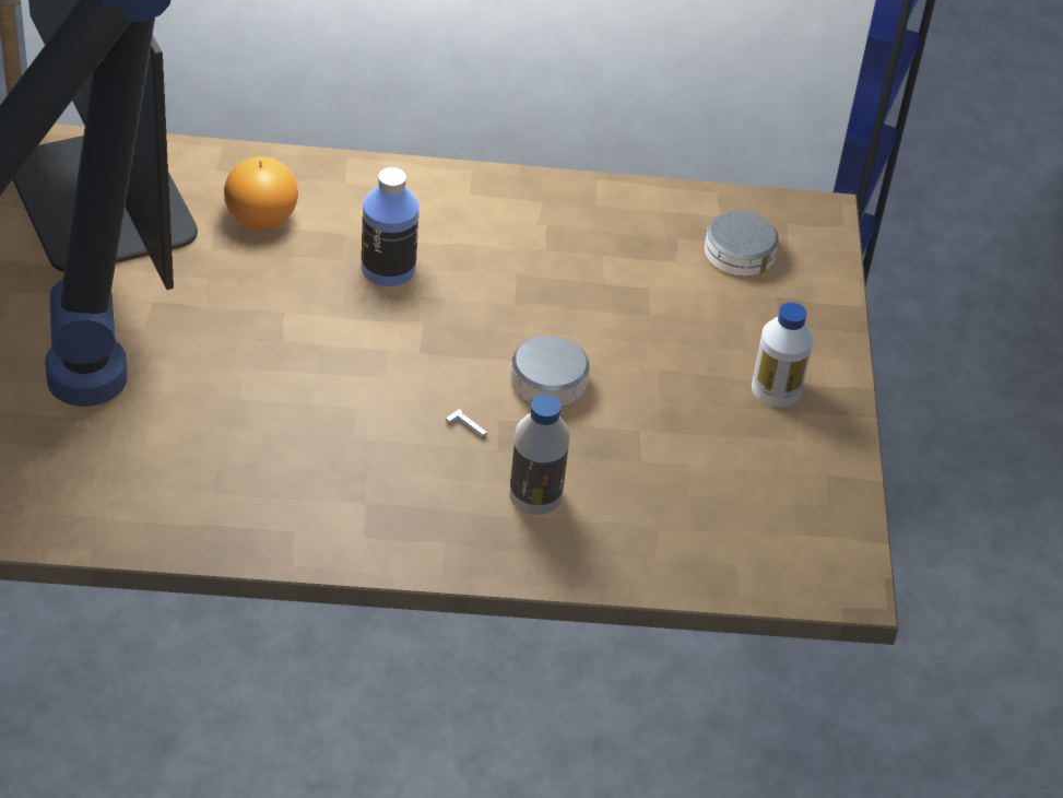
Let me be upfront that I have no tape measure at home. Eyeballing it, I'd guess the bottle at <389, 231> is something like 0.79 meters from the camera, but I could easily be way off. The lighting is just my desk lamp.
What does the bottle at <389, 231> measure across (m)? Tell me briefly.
0.06 meters wide.
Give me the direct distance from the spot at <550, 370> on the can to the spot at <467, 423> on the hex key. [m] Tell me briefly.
0.11 meters
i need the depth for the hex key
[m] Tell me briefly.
It's roughly 2.4 meters from the lens.
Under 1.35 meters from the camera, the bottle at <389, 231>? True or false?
False.
